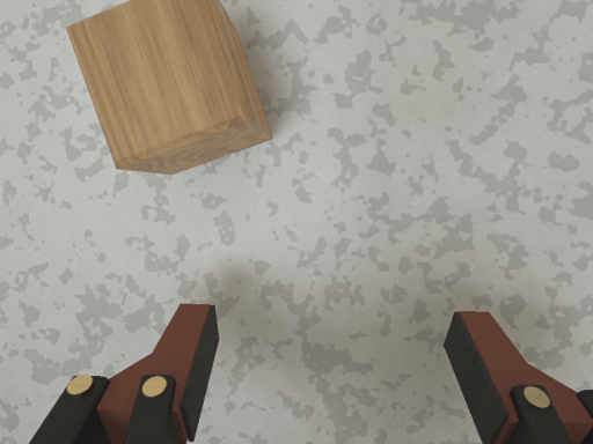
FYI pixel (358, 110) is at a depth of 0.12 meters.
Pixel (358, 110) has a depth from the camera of 0.12 meters.
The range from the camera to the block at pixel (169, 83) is 0.088 meters.
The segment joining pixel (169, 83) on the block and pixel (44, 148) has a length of 0.072 meters.
